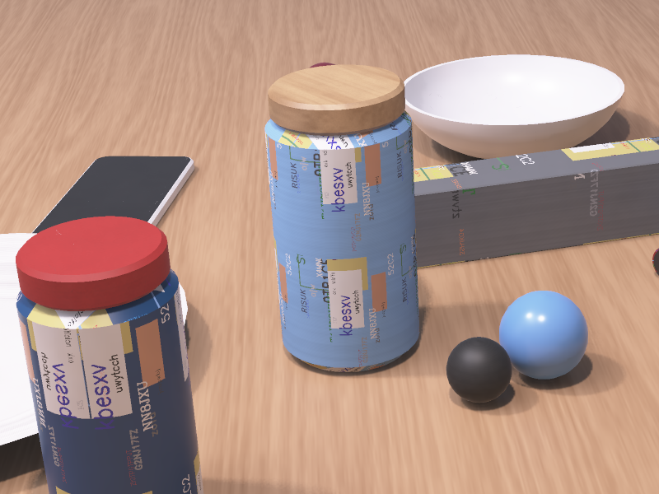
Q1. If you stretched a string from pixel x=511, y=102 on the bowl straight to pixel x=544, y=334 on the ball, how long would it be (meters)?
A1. approx. 0.396 metres

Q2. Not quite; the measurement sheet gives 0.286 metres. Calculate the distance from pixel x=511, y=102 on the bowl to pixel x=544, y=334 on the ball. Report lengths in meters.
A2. 0.286 metres

